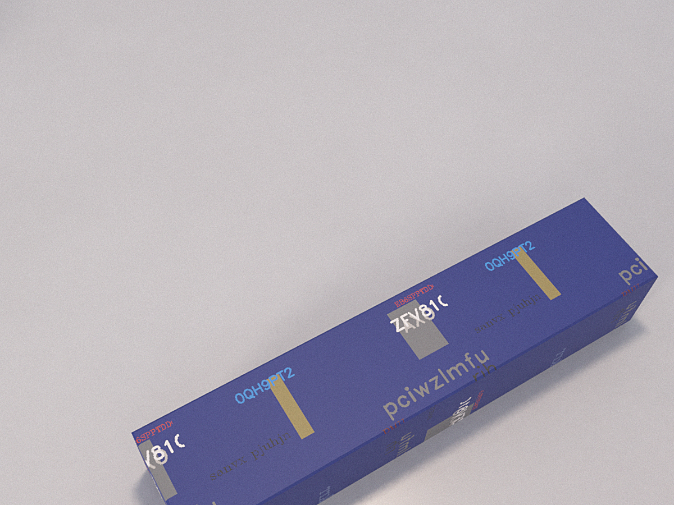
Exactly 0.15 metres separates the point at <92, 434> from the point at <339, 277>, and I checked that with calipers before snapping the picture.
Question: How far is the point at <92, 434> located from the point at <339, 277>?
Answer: 0.15 metres.

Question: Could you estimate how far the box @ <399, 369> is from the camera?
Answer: 0.392 metres.

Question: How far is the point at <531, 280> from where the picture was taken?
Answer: 0.421 metres.

